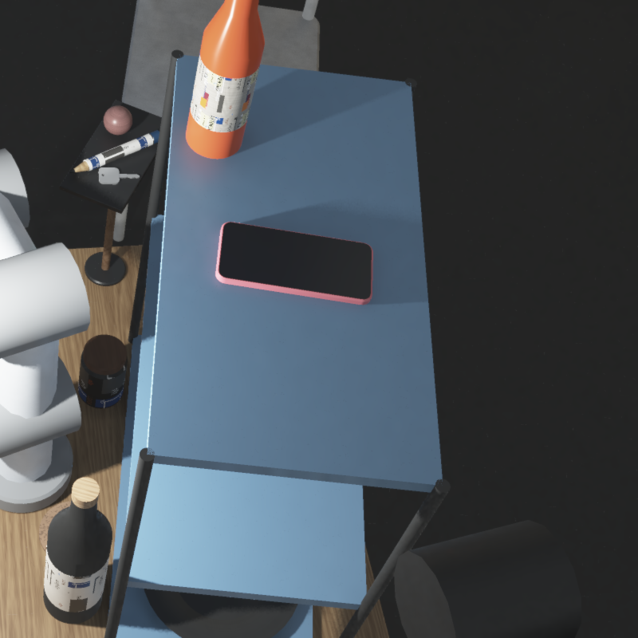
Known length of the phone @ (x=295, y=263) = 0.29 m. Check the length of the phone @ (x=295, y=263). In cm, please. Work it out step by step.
True size = 29.0 cm, as given
There's nothing to calculate: the length is 29.0 cm.
